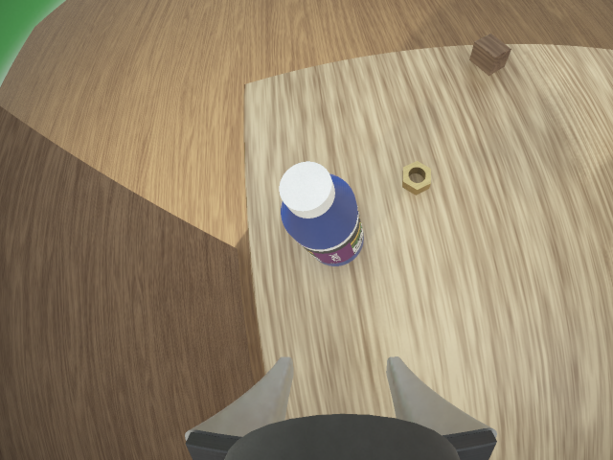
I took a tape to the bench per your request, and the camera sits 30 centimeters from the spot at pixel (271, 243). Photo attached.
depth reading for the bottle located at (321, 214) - 18.1 centimeters
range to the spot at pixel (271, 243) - 30 centimeters
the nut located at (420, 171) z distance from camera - 27.8 centimeters
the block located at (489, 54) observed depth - 27.1 centimeters
